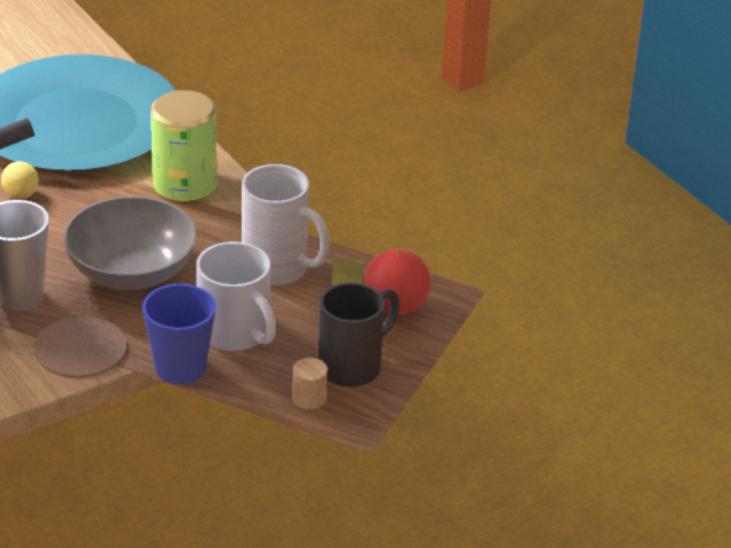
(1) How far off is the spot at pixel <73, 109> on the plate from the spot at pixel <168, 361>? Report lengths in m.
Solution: 0.53
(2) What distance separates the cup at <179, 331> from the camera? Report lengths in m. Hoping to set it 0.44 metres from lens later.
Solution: 2.11
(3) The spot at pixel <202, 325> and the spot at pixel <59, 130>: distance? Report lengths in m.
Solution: 0.5
